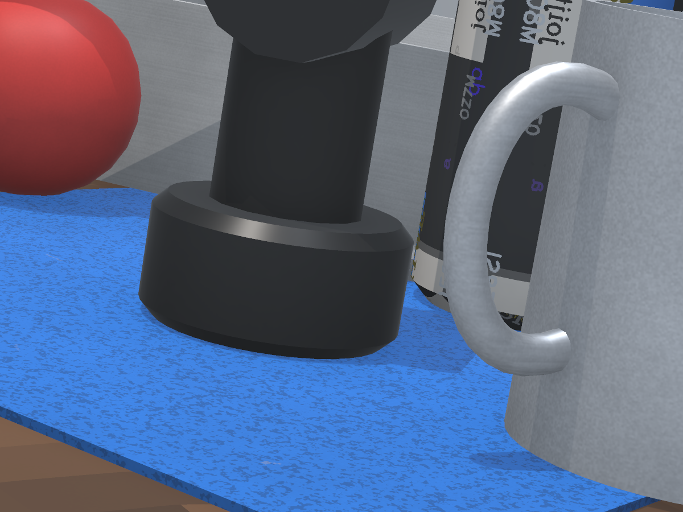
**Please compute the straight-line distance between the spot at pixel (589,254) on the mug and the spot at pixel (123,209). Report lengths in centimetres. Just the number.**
28.2

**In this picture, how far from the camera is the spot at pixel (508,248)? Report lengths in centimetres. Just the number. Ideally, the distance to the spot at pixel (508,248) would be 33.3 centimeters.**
55.8

